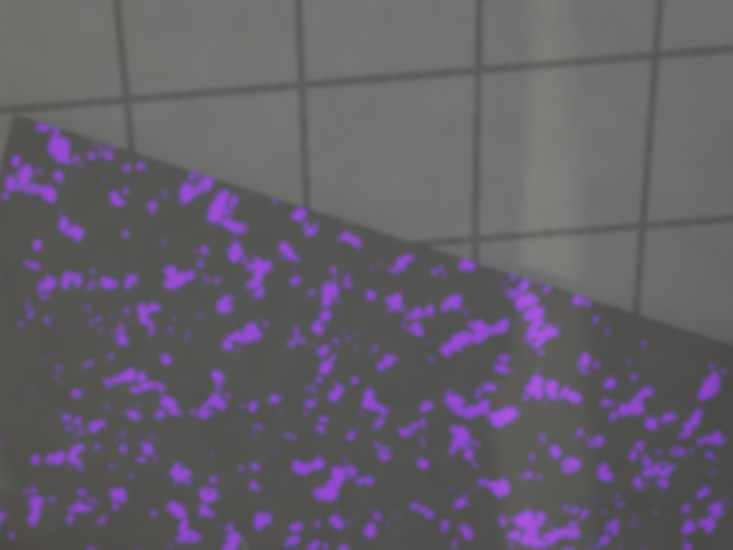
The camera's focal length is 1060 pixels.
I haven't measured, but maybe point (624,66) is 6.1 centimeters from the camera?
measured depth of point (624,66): 12.5 centimeters.
